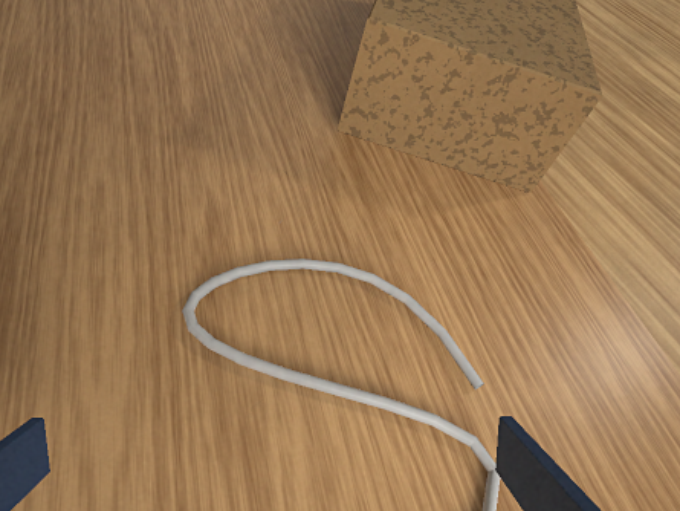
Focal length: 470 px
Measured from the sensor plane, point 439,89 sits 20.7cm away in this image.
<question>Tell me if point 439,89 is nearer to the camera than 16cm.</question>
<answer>Nope.</answer>
